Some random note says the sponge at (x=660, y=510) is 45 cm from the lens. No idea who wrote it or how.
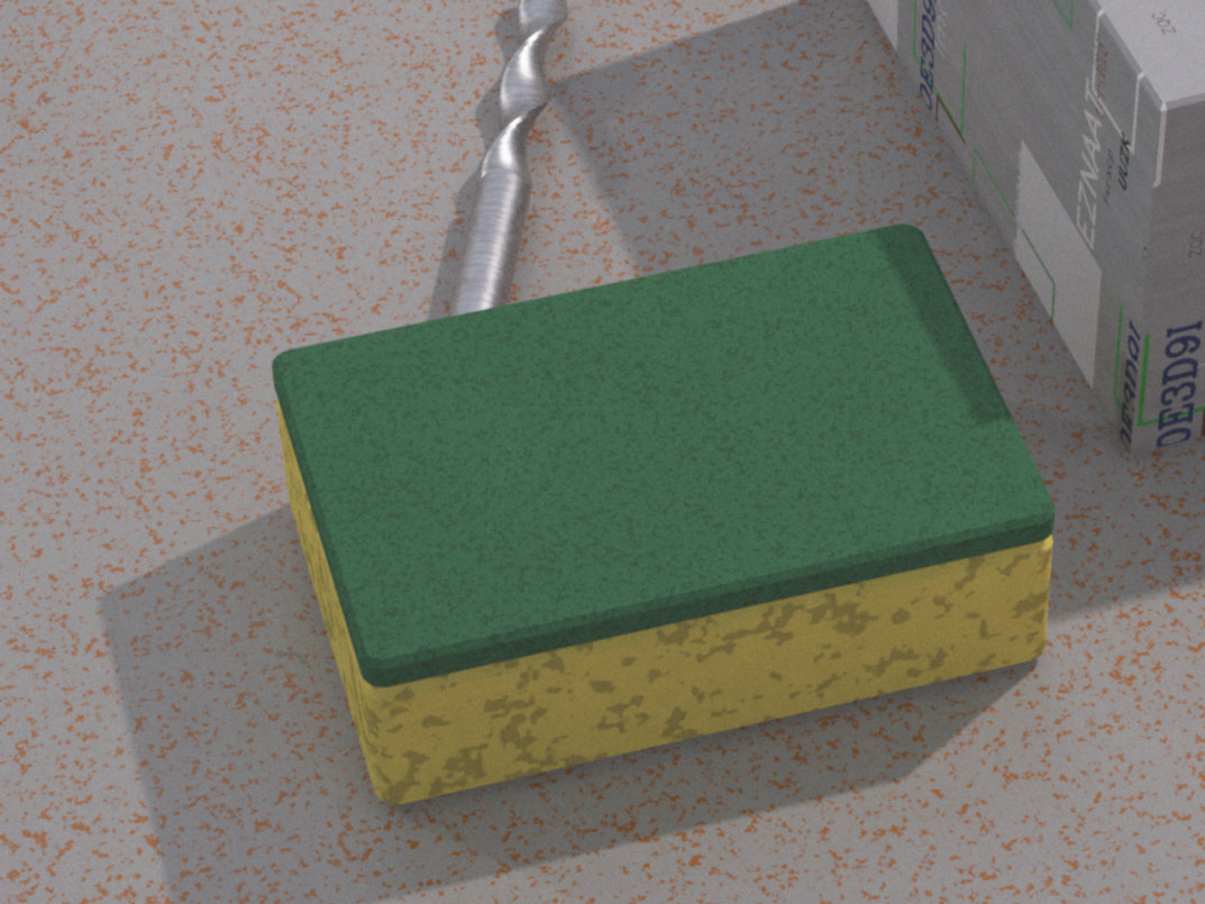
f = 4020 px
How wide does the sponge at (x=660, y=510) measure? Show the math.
Distance from the camera ~ 61.5 cm
Endpoints: (621, 282), (723, 730)
Apparent size = sqrt((723 - 621)**2 + (730 - 282)**2) = 459 px
Actual size = distance from the camera * apparent size / focal length = 61.5 * 459 / 4020 = 7.0 cm
